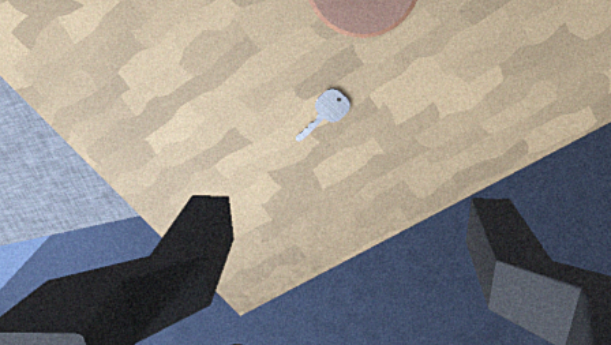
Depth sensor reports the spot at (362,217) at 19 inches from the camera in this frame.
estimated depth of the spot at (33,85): 17.6 inches
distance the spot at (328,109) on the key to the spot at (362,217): 4.6 inches
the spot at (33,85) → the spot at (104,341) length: 16.5 inches
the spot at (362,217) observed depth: 19 inches
